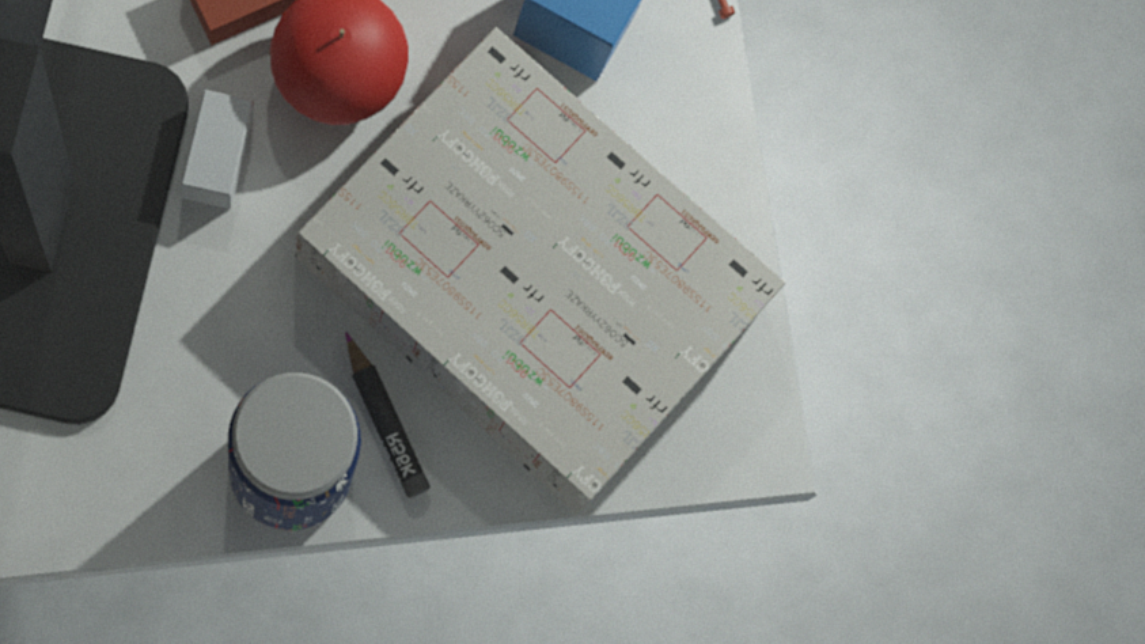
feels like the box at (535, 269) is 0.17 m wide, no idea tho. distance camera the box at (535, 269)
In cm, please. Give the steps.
True size: about 21.8 cm
Endpoints: (392, 133), (680, 398)
Apparent size = sqrt((680 - 392)^2 + (398 - 133)^2) = 391 px
Focal length: about 2610 px
Depth = focal length * true size / apparent size = 2610 * 21.8 / 391 = 145.5 cm
